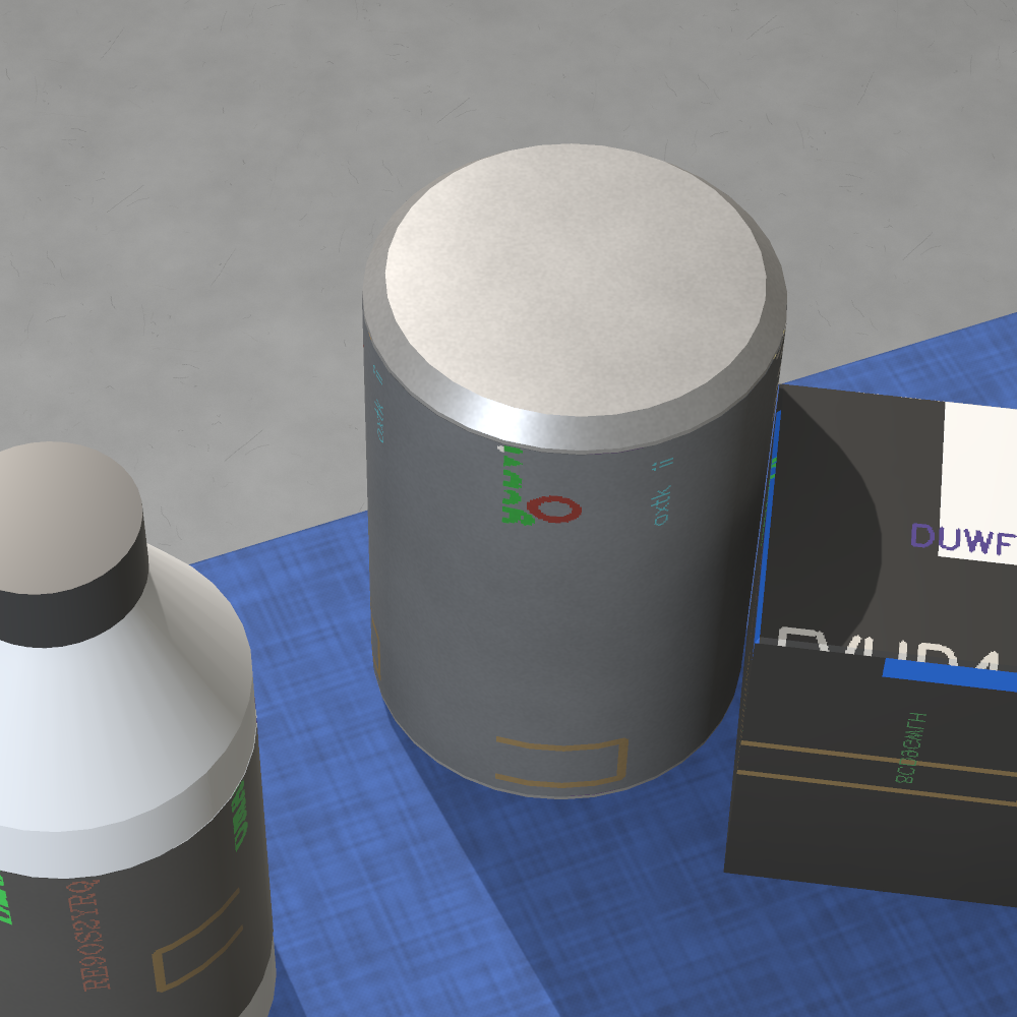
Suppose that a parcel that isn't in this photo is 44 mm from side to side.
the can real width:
72 mm
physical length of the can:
126 mm
